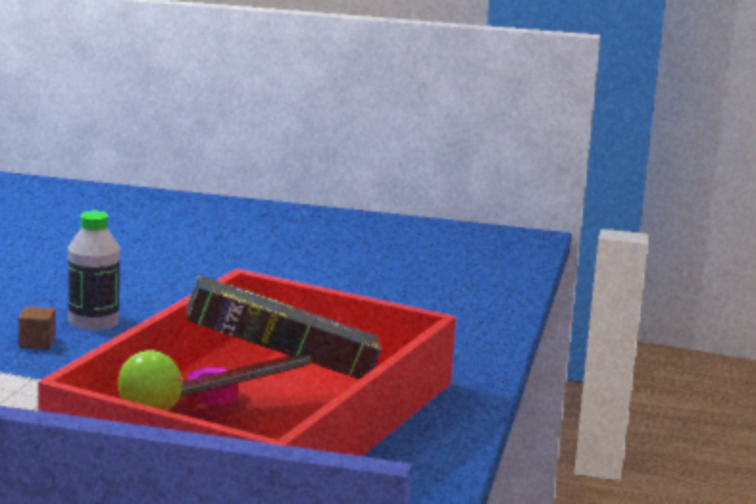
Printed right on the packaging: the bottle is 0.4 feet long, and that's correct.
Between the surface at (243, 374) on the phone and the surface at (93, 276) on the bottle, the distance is 0.9 feet.
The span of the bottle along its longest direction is 0.4 feet.
